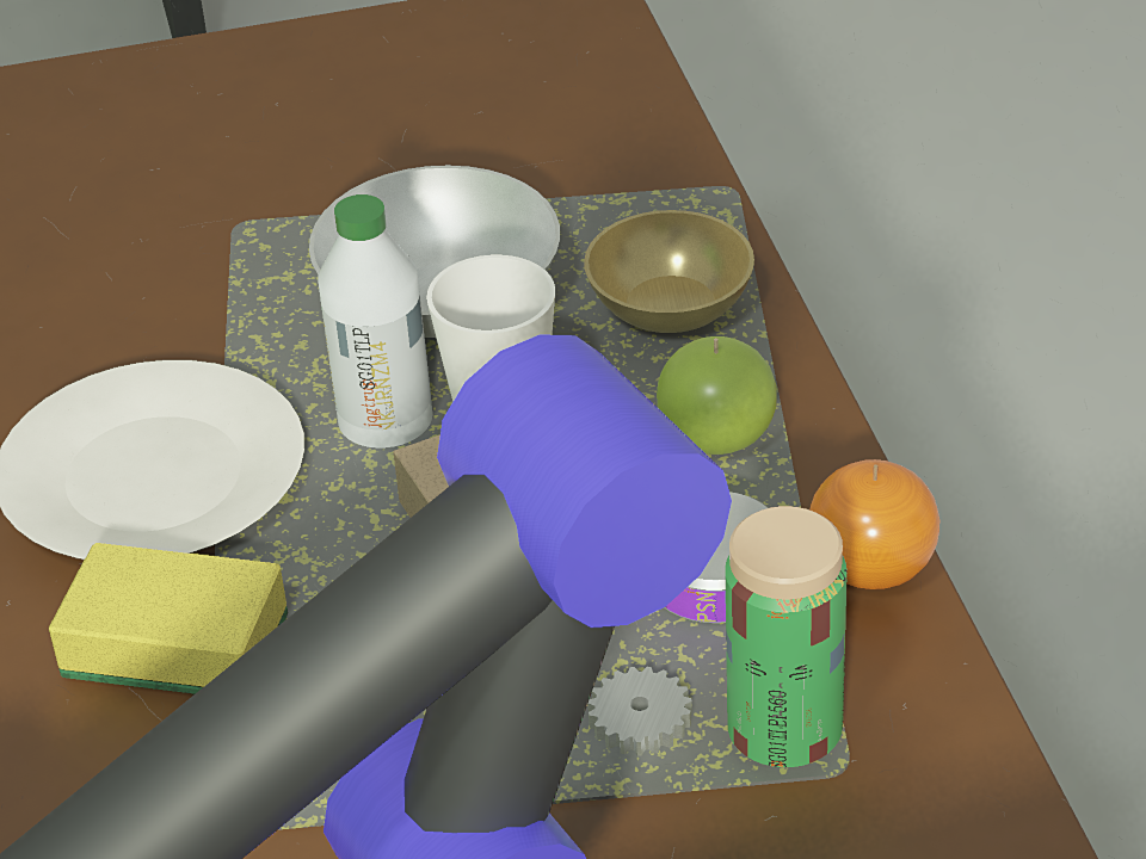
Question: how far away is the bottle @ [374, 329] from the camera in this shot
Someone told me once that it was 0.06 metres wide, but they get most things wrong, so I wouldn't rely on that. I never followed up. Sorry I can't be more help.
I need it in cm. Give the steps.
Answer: Physical span: about 5.8 cm
Edge pixels: (325, 327), (420, 314)
Span in the image = sqrt((420 - 325)^2 + (327 - 314)^2) = 96 px
Focal length: about 2650 px
Distance from the camera = focal length * physical span / span in the image = 2650 * 5.8 / 96 = 160.1 cm
